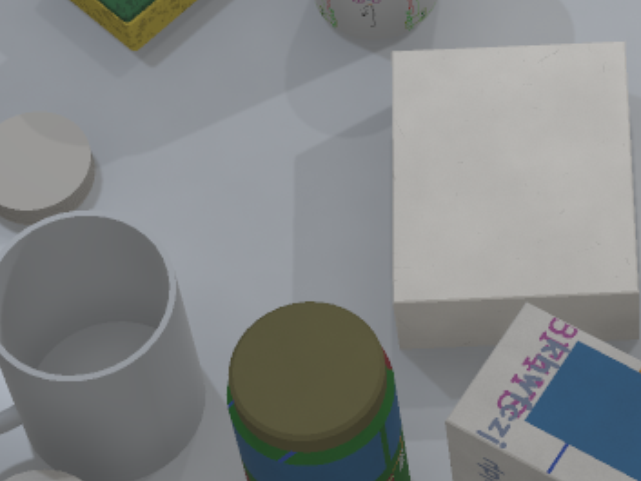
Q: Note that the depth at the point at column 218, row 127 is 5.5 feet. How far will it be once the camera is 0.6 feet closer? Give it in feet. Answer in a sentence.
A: It works out to 4.9 feet.
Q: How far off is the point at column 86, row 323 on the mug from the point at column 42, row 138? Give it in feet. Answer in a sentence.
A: I get 0.4 feet.
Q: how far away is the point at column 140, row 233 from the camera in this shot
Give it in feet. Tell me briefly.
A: 5 feet from the camera.
